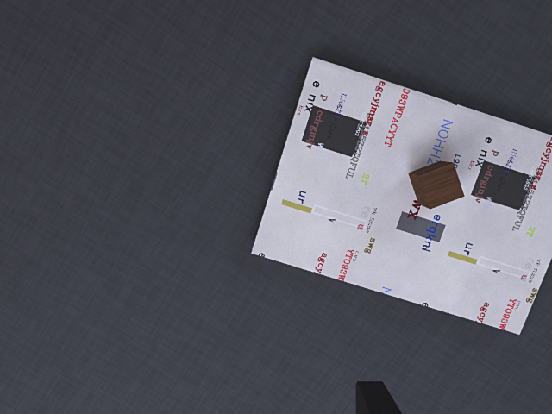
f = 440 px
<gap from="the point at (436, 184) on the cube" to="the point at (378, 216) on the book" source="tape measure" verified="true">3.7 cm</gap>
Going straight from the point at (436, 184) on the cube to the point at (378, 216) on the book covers 3.7 cm.
